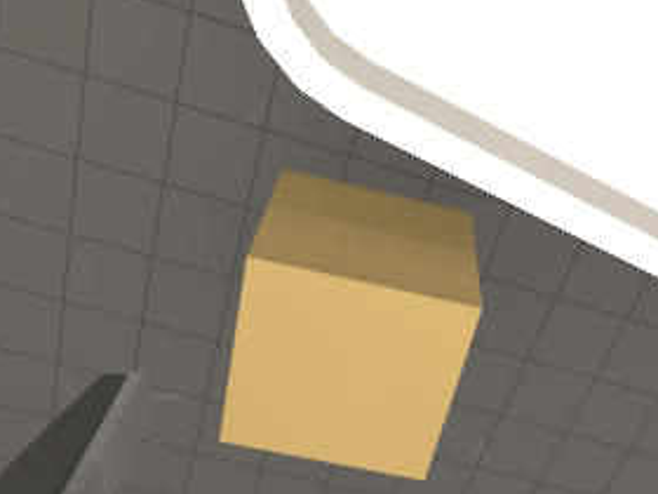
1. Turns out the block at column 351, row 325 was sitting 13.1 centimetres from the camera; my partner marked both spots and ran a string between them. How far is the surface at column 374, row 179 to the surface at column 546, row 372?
5.8 centimetres
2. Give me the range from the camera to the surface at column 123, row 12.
15.2 centimetres
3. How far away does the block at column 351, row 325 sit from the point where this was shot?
13.1 centimetres
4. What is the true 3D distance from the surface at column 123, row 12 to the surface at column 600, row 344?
11.3 centimetres
